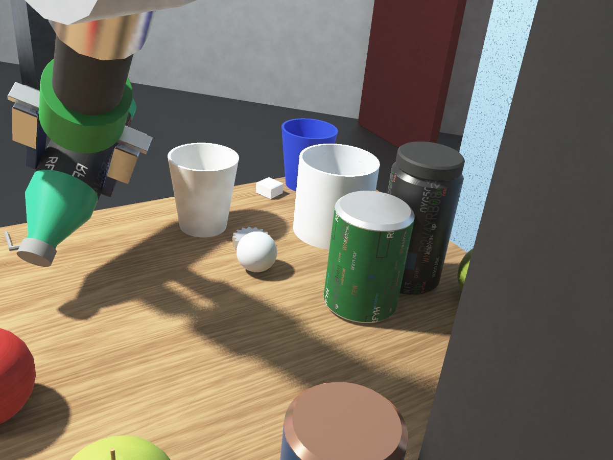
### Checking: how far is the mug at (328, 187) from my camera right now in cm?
67.1 centimeters.

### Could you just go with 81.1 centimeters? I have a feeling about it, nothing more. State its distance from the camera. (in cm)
67.1 centimeters.

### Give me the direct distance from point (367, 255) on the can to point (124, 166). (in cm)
22.6 centimeters.

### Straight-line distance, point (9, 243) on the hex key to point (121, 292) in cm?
15 centimeters.

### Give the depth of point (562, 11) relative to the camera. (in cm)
18.8 centimeters.

